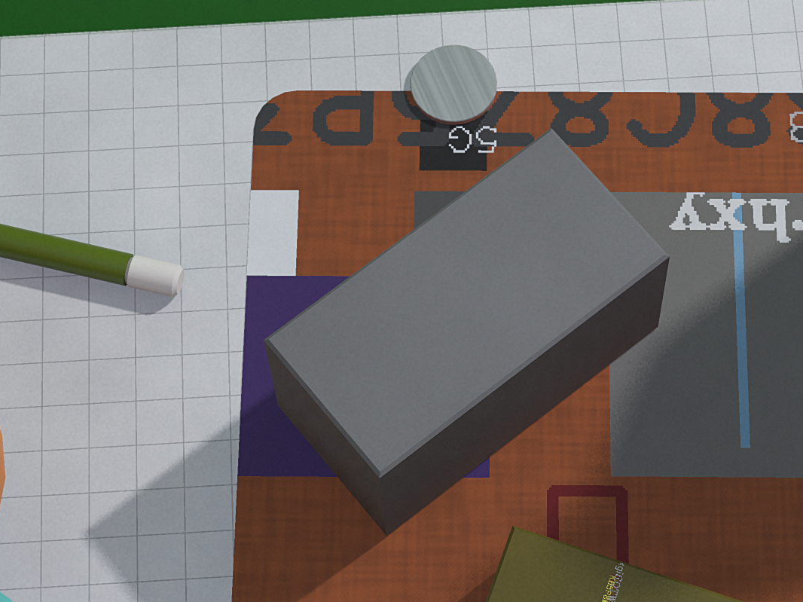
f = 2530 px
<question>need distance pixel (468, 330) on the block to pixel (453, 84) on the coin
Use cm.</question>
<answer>Roughly 9.8 cm.</answer>
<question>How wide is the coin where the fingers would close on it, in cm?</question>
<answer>Roughly 2.3 cm.</answer>
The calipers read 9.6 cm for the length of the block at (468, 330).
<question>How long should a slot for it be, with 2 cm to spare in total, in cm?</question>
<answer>11.6 cm.</answer>
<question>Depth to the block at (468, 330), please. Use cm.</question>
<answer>Roughly 59.2 cm.</answer>
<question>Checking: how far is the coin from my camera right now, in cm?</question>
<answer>Roughly 66.6 cm.</answer>
